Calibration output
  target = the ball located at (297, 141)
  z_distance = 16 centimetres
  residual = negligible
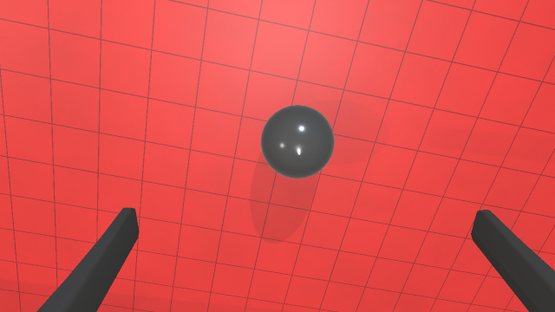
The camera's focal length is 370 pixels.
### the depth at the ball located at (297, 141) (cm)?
16 centimetres.

